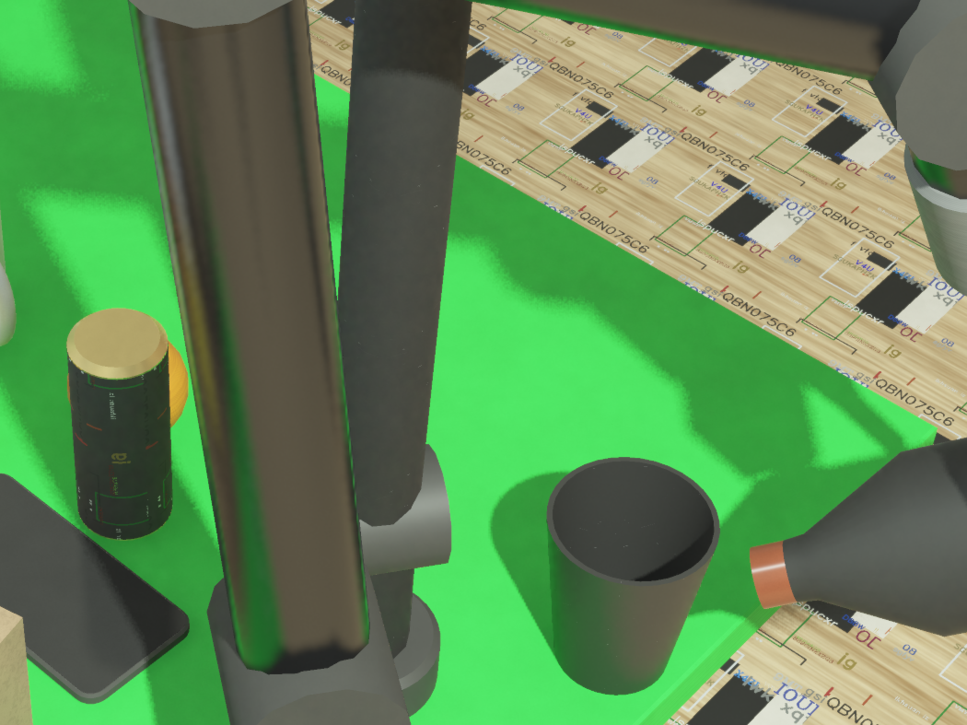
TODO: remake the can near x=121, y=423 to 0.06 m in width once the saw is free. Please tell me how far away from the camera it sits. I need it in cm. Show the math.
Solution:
True size ≈ 5.2 cm
Edge pixels: (72, 426), (170, 422)
Size in pixels = √((170 − 72)² + (426 − 422)²) = 98 px
Focal length ≈ 2410 px
Distance from the camera = focal length × true size ÷ size in pixels = 2410 × 5.2 ÷ 98 = 127.9 cm
